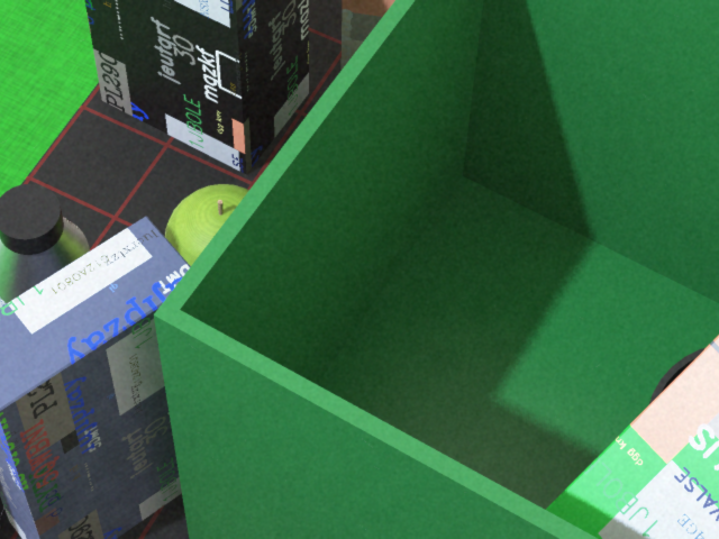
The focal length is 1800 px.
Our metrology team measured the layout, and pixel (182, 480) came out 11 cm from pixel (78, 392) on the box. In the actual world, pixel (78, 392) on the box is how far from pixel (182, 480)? 11 cm
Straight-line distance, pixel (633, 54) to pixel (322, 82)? 30.1 cm
